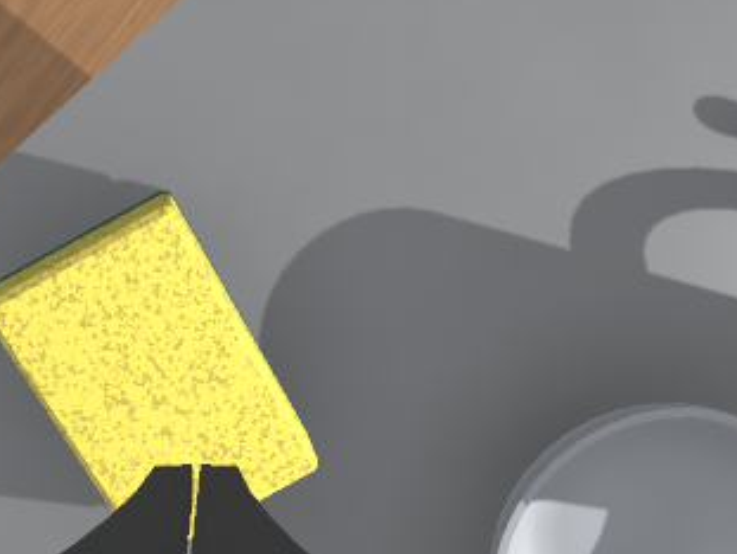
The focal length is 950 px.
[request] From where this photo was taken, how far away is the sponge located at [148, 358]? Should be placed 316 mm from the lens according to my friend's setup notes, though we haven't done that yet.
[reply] approximately 252 mm
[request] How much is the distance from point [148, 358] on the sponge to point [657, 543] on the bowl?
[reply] approximately 188 mm
